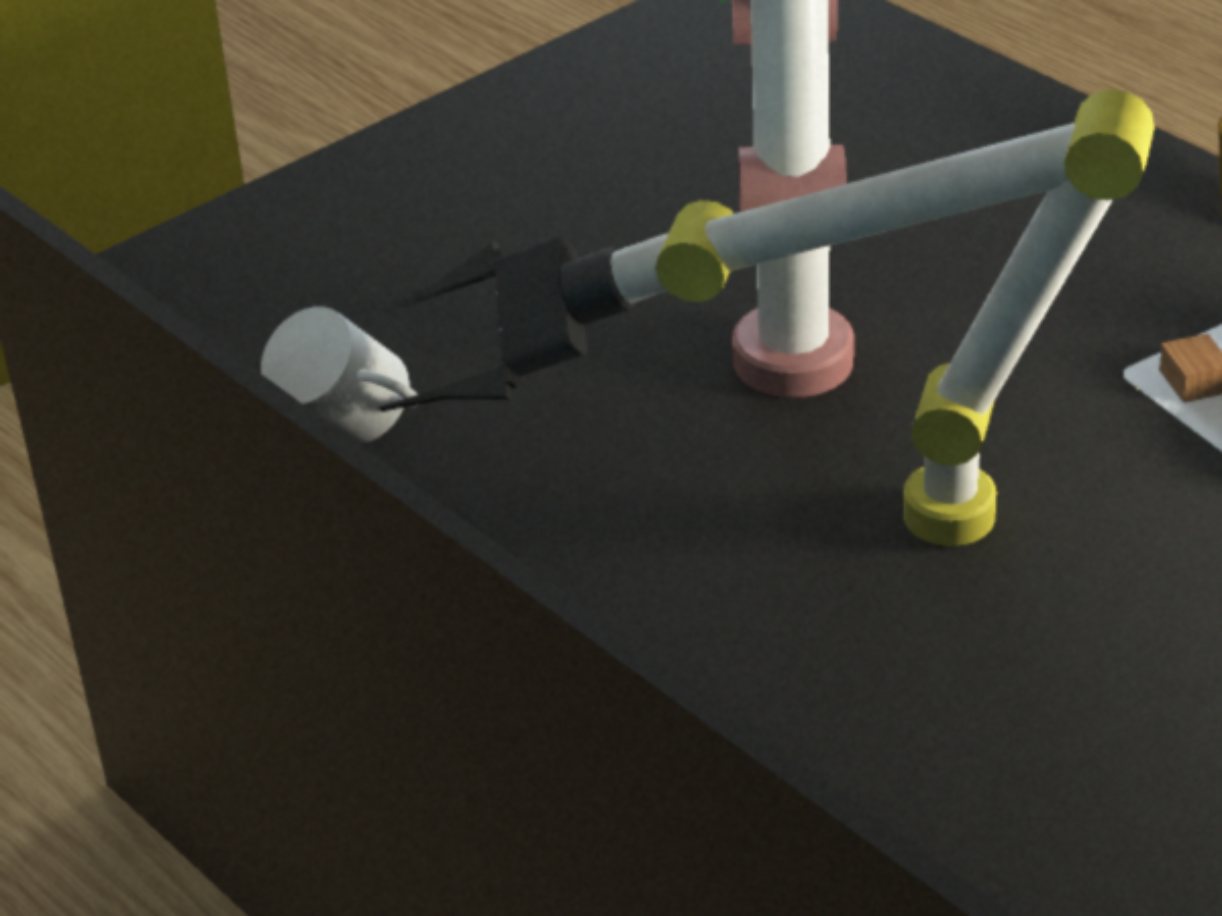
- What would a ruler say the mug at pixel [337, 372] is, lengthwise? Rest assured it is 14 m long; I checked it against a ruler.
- Roughly 0.13 m. The 14 m figure must have the wrong number or unit.
